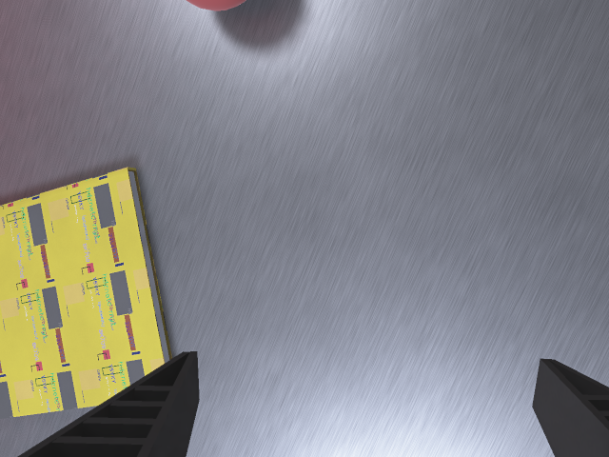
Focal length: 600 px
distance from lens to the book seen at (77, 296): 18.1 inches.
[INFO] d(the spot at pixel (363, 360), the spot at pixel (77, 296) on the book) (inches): 8.9
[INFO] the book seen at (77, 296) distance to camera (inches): 18.1
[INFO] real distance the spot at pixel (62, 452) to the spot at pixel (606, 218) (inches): 12.9
